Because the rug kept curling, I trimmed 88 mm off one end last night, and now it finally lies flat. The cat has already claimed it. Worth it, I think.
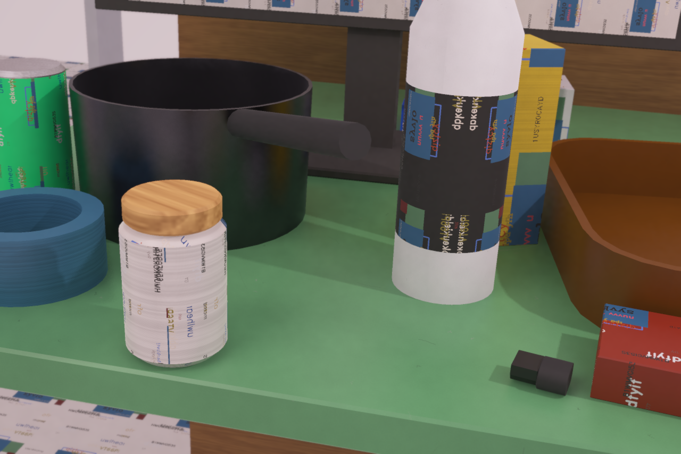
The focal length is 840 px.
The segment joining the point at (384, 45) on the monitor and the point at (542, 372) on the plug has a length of 475 mm.
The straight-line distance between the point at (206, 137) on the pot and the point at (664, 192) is 461 mm.
